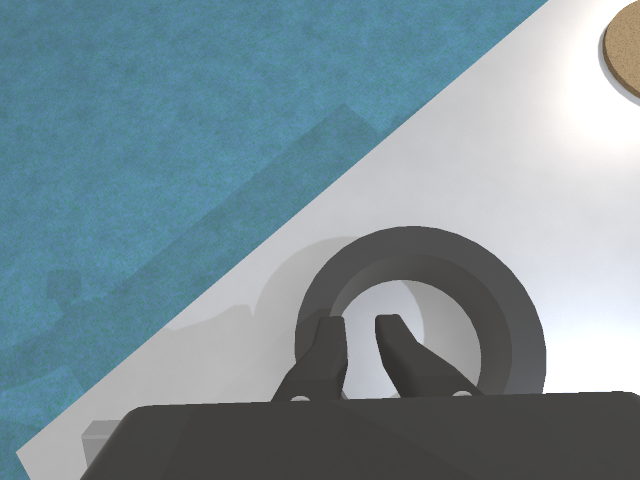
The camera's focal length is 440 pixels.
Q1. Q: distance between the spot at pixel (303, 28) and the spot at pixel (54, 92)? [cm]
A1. about 71 cm

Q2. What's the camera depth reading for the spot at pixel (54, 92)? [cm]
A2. about 120.8 cm

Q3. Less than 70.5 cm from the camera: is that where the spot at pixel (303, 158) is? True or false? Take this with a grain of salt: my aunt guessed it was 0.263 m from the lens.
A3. false

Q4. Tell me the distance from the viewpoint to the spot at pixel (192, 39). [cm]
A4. about 122.8 cm

